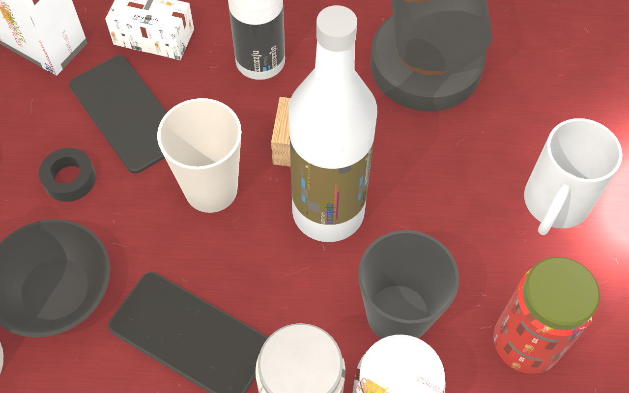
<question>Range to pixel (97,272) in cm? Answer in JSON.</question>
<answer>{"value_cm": 83.9}</answer>
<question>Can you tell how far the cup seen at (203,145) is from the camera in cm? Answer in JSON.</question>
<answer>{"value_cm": 87.6}</answer>
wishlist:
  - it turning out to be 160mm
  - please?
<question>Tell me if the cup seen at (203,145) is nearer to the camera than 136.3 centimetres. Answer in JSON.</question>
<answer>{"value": true}</answer>
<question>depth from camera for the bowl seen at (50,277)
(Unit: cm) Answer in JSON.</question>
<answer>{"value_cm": 84.7}</answer>
